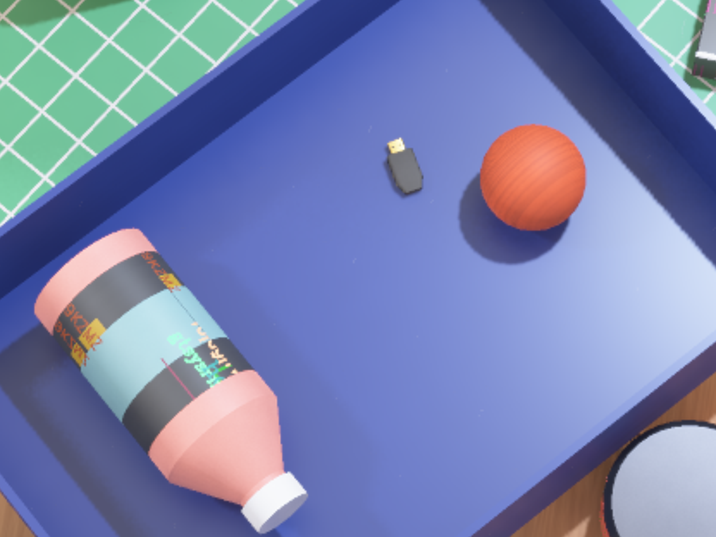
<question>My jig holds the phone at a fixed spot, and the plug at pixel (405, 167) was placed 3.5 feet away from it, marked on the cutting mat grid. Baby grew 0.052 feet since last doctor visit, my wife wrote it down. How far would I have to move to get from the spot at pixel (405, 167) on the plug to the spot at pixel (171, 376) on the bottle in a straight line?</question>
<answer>0.5 feet</answer>
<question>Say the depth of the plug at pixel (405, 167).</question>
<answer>3.5 feet</answer>
